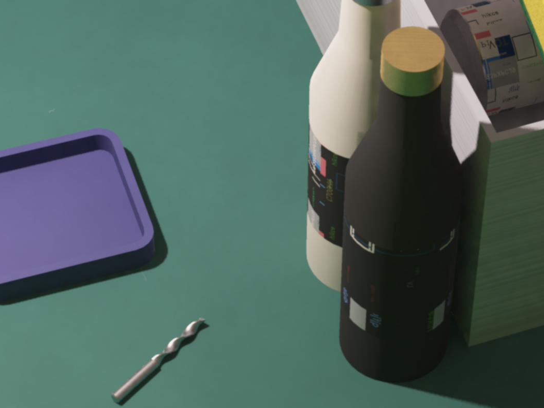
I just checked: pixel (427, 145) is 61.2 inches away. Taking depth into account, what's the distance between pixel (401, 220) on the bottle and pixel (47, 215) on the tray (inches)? 14.2 inches
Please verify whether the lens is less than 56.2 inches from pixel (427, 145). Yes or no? no
